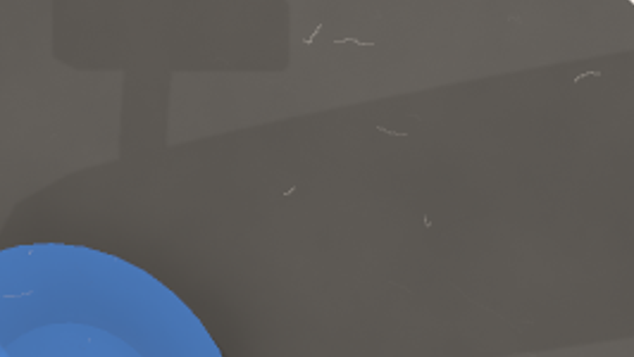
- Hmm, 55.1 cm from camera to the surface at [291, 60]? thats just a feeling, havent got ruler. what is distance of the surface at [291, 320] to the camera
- 32.9 cm
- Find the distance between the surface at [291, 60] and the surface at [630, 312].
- 15.3 cm
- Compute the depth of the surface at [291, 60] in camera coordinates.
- 32.2 cm
